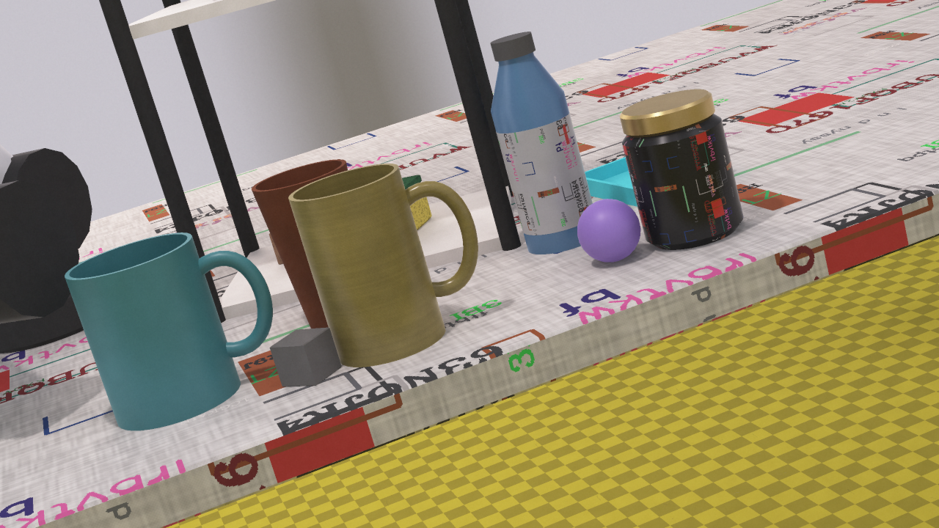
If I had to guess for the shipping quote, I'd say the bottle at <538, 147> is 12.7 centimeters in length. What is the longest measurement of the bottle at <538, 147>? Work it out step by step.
Distance ≈ 101.9 cm
Endpoints: (510, 35), (566, 250)
Size in the image = √((566 − 510)² + (250 − 35)²) = 222 px
Focal length ≈ 1440 px
Physical size = distance × size in the image ÷ focal length = 101.9 × 222 ÷ 1440 = 15.7 cm
